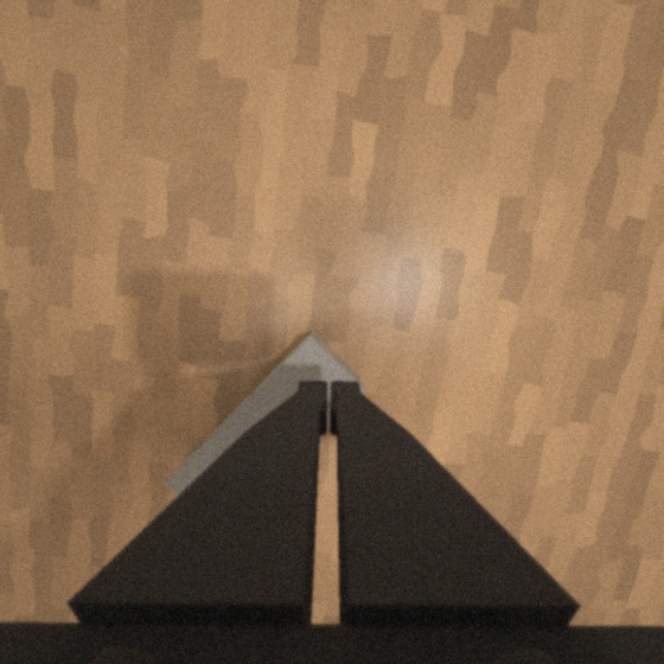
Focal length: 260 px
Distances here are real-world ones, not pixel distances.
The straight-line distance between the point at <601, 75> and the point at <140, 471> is 33.1 centimeters.
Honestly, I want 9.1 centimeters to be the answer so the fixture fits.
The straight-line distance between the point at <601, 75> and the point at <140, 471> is 33.1 centimeters.
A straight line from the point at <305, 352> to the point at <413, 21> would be 17 centimeters long.
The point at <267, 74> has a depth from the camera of 13.2 centimeters.
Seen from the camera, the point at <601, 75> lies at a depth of 13.4 centimeters.
